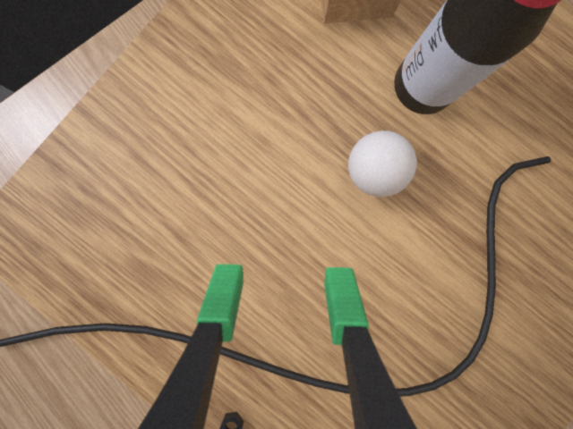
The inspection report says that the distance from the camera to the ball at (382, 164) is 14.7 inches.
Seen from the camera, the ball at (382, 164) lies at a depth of 14.7 inches.
